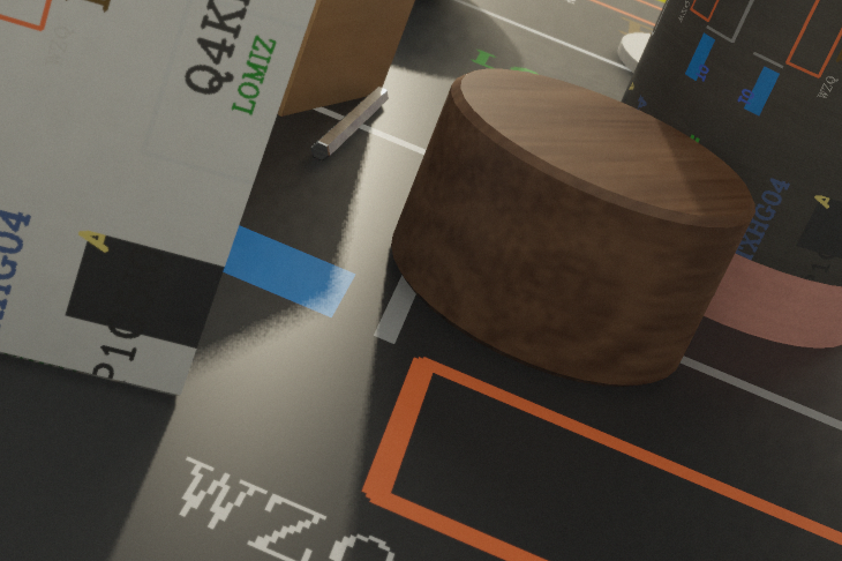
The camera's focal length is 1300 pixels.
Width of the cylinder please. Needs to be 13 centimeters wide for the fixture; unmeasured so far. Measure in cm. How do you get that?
Depth ≈ 22.6 cm
Edges: (420, 165), (713, 296)
Size in pixels = √((713 - 420)² + (296 - 165)²) = 321 px
Real size = depth × size in pixels / focal length = 22.6 × 321 / 1300 = 5.6 cm
